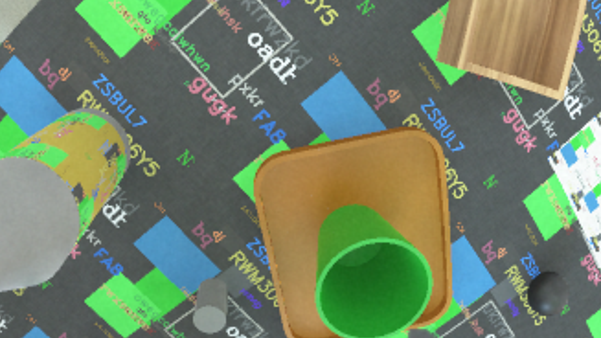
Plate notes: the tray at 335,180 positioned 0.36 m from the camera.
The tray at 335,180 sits 0.36 m from the camera.
